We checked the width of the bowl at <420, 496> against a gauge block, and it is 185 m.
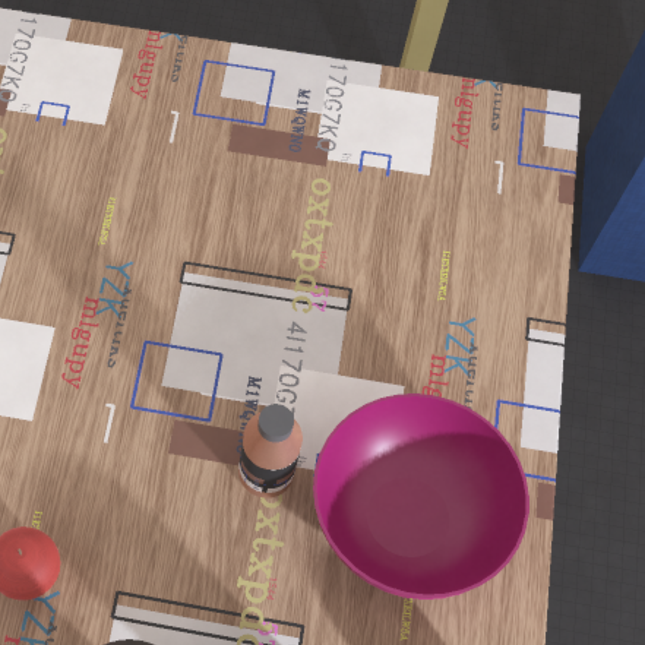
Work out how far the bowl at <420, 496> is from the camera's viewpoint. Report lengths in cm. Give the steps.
185 m can't be right, so I'll go by the picture.
Physical size ~ 18.5 cm
Edge pixels: (315, 496), (528, 496)
Size in the image = 528 - 315 = 213 px
Focal length ~ 1340 px
Depth = focal length * physical size / size in the image = 1340 * 18.5 / 213 = 116.4 cm
